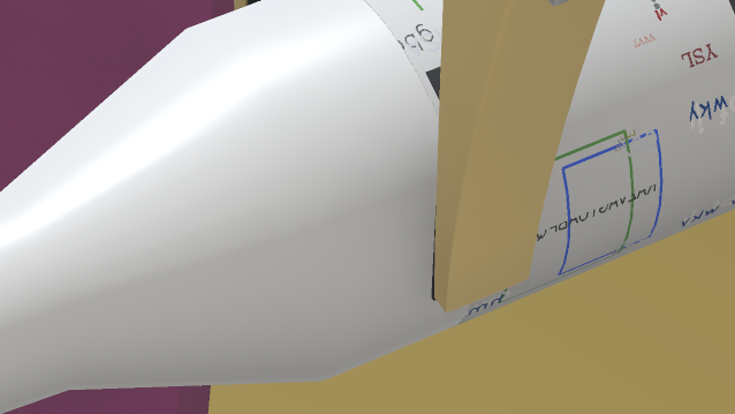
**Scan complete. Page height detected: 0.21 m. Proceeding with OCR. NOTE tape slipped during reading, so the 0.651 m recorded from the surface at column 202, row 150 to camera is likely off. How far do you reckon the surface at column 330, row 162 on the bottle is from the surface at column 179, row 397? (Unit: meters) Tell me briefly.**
approx 0.557 m

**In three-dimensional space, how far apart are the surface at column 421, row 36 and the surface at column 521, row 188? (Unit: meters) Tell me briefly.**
Straight line: 0.033 m.

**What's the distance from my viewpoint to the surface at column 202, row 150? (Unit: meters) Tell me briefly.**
Around 0.487 m.

